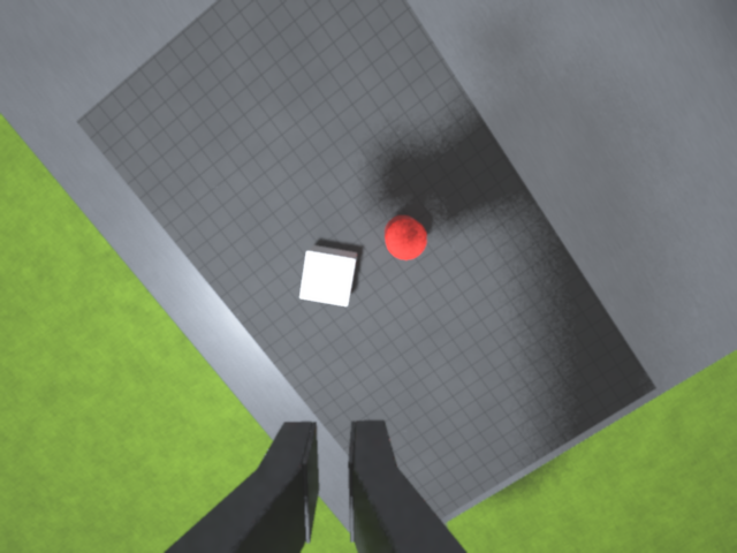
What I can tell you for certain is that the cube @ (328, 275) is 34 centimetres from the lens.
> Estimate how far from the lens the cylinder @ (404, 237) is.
32 centimetres.
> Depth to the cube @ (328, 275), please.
34 centimetres from the camera.
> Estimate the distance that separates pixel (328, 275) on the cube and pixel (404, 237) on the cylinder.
Straight line: 6.9 centimetres.
